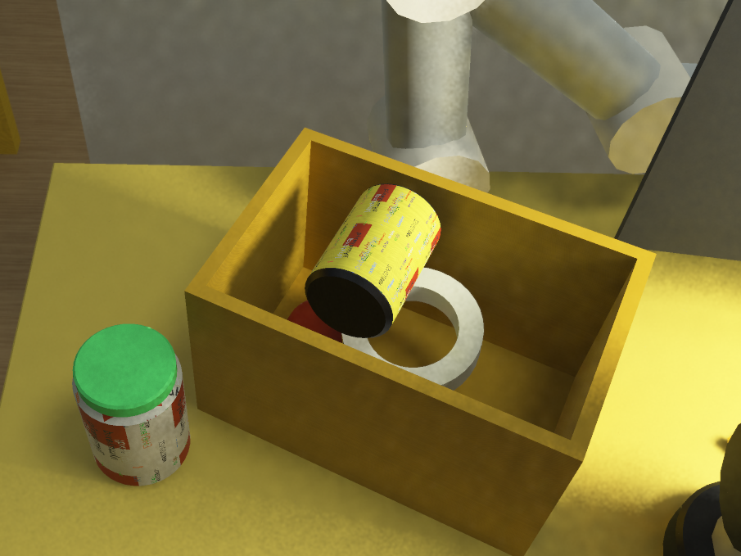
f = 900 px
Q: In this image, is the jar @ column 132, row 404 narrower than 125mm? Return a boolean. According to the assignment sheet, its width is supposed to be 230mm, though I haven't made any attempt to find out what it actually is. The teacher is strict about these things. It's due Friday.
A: true
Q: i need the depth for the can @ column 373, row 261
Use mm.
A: approximately 672mm
